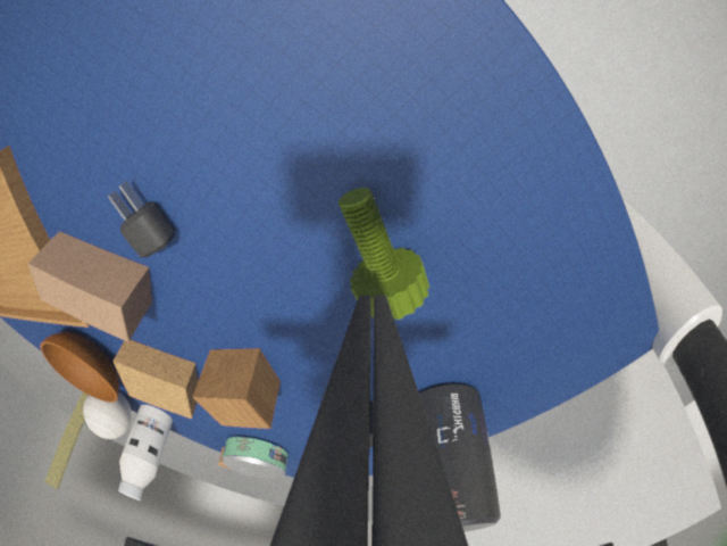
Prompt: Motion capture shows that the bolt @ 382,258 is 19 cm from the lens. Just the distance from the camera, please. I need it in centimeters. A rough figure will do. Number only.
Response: 19

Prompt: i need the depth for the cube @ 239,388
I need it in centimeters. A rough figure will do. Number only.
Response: 27

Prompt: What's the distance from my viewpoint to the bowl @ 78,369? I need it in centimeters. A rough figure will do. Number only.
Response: 34

